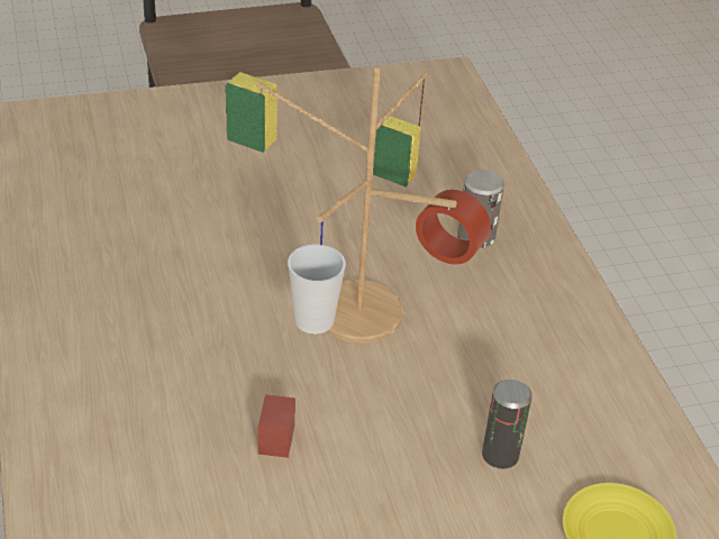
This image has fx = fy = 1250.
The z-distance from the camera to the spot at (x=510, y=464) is 1.74 m.
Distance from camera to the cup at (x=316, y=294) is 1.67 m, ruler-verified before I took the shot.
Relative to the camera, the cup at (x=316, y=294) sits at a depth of 1.67 m.
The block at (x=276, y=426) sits 1.7 m from the camera.
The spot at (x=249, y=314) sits 1.95 m from the camera.
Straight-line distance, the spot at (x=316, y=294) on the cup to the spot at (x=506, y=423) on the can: 0.31 m.
